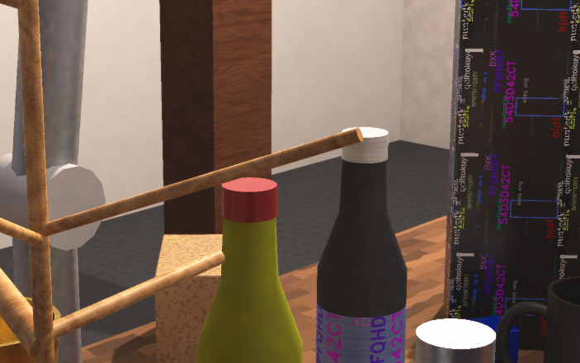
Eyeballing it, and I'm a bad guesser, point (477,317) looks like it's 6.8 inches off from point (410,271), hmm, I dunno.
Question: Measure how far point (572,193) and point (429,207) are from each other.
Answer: 122.3 inches

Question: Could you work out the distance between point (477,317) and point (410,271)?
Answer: 8.1 inches

